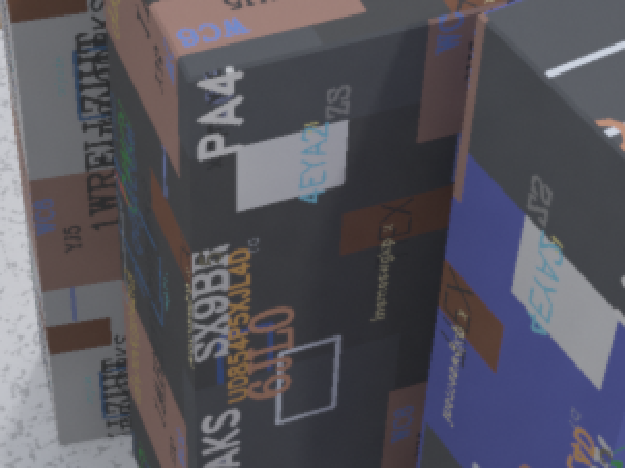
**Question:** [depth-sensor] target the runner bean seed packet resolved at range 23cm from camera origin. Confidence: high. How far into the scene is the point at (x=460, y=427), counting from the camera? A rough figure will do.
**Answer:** 42cm.

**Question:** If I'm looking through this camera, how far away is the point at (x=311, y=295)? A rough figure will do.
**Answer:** 41cm.

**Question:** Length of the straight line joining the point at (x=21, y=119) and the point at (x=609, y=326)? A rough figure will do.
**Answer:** 17cm.

